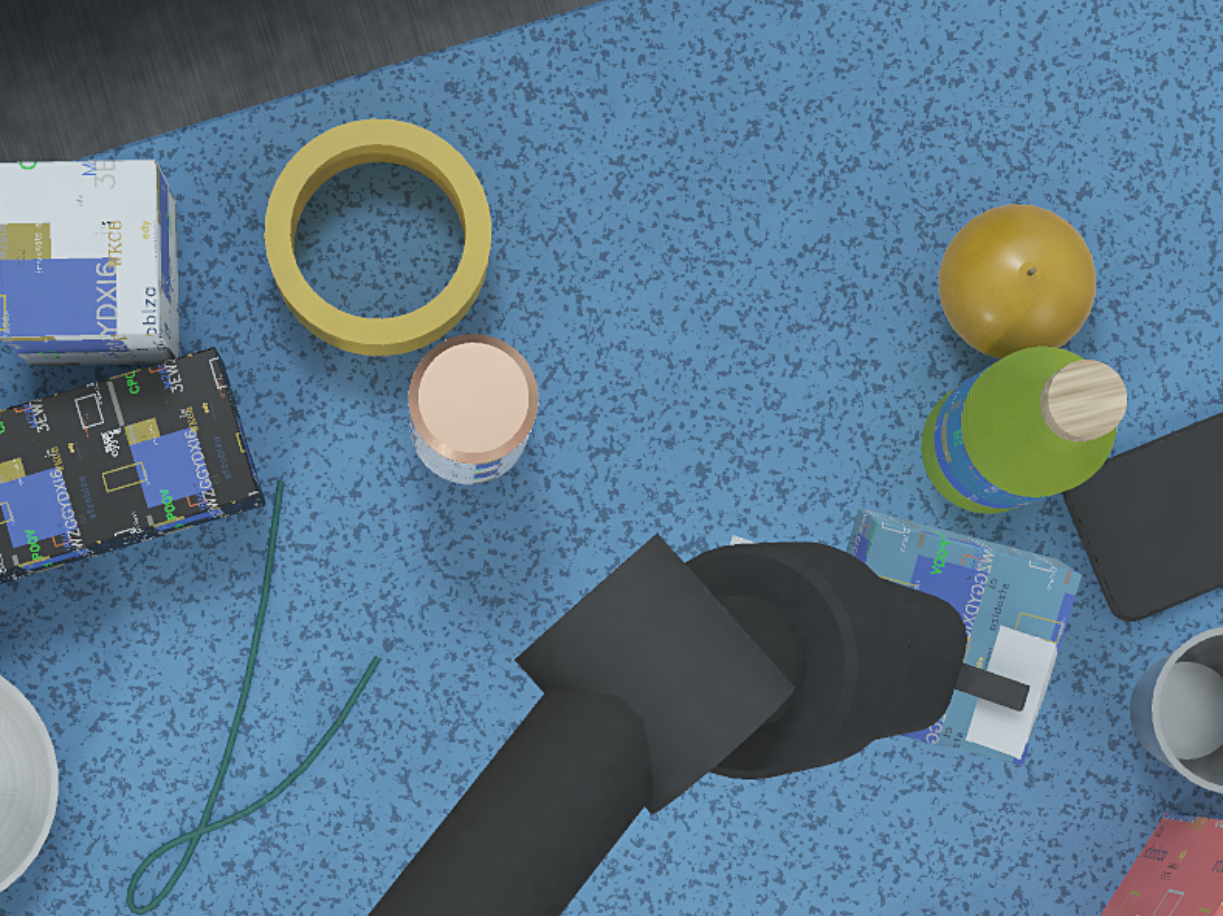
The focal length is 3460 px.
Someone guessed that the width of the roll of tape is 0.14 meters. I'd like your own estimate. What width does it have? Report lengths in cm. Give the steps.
Depth ≈ 149.5 cm
Endpoints: (265, 237), (490, 237)
Size in pixels = 490 − 265 = 225 px
Real size = depth × size in pixels / focal length = 149.5 × 225 / 3460 = 9.7 cm
